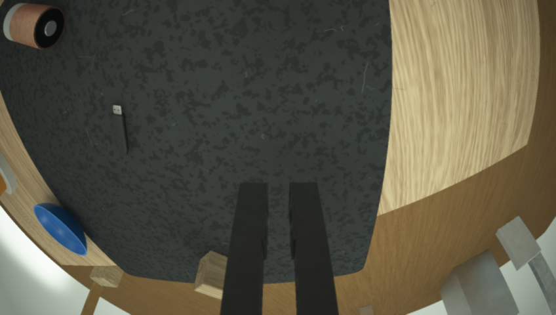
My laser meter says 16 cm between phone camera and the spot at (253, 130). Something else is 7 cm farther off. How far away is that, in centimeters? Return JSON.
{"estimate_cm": 23}

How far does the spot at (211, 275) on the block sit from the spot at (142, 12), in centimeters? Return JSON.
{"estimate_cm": 26}

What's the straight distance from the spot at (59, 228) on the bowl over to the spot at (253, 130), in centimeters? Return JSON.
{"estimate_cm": 40}

